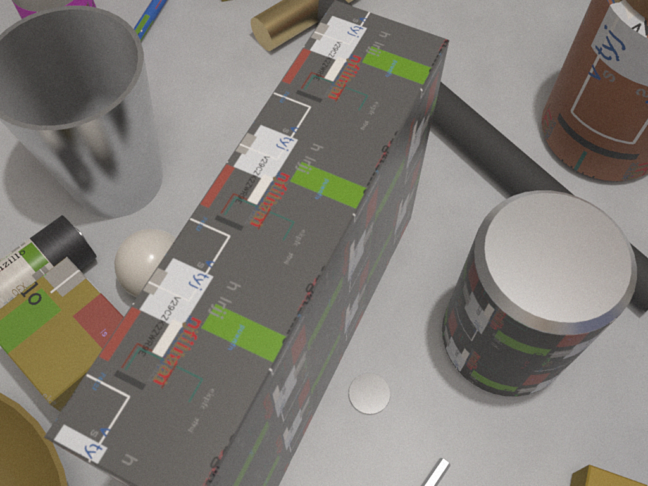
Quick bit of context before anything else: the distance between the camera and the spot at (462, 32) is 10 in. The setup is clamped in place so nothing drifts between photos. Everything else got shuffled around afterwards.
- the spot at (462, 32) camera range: 10 in
